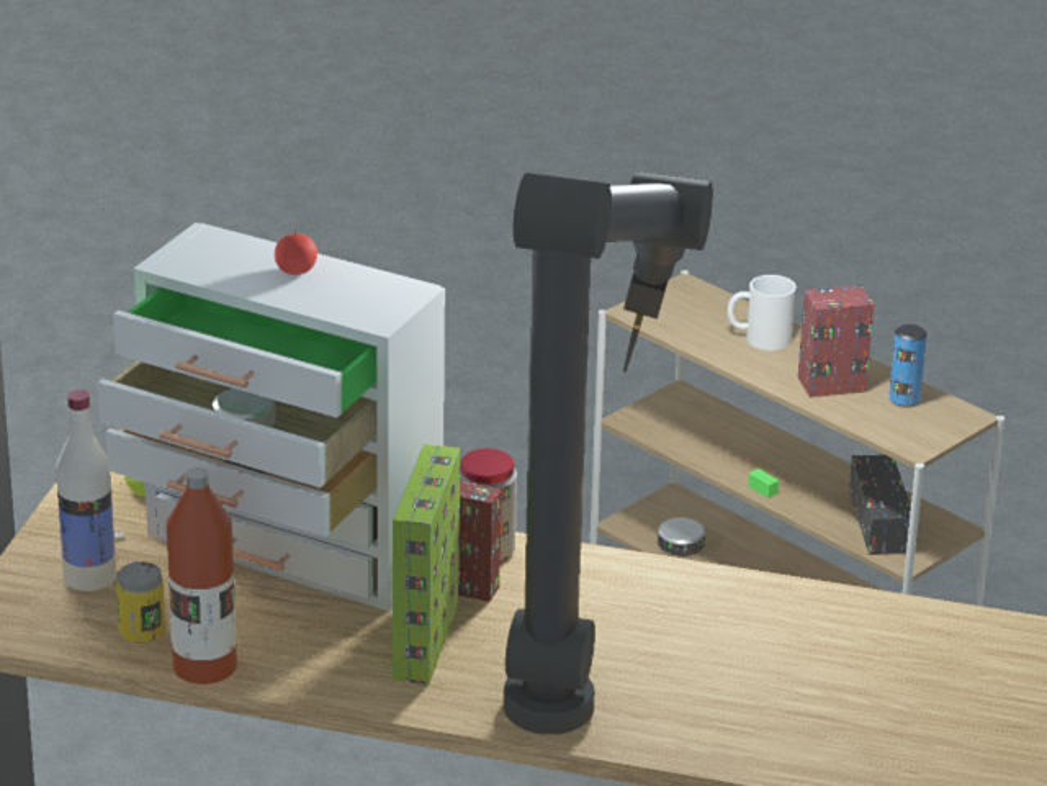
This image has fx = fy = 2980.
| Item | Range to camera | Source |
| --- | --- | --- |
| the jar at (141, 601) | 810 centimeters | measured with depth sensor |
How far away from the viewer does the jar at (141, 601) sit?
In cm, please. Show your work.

Distance from the camera ~ 810.0 cm (your figure)
Answer: 810.0 cm
